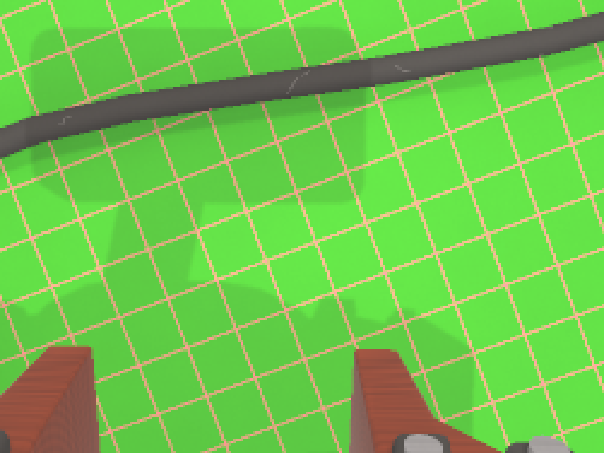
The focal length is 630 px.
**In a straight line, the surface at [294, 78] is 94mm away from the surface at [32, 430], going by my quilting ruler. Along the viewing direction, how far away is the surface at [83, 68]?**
155mm

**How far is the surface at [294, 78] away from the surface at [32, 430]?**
94mm

